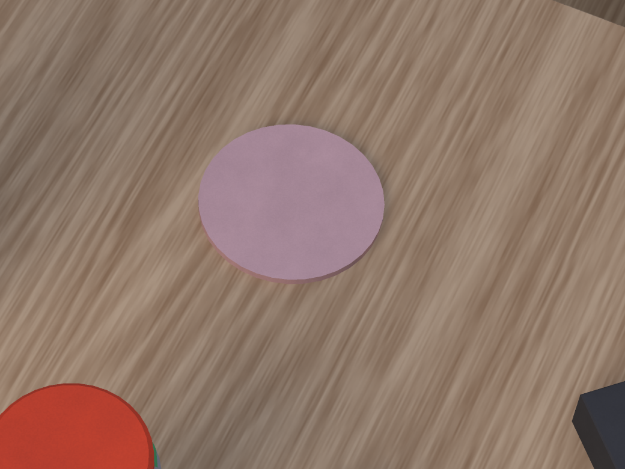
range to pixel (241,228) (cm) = 104
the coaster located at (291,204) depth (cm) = 104.9
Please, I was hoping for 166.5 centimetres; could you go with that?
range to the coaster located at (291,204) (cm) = 104.9
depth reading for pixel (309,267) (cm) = 103
